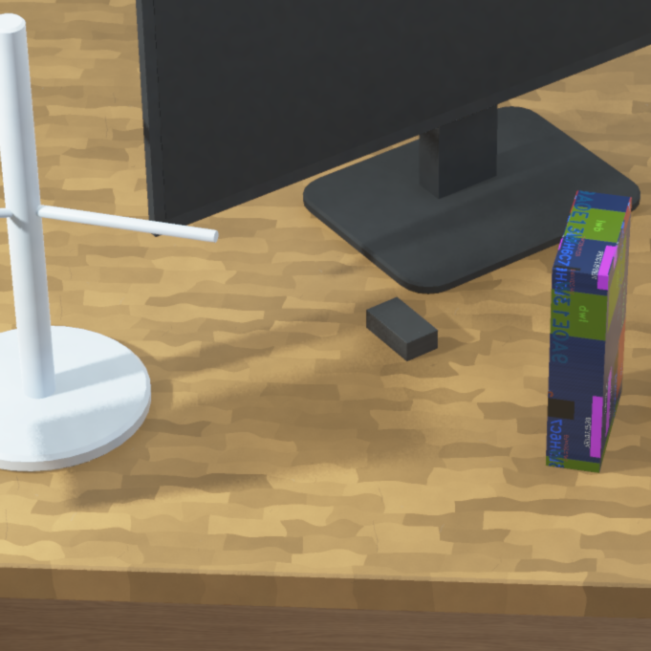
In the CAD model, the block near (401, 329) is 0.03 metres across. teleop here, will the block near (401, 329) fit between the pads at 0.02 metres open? Nope.
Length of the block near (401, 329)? About 0.05 metres.
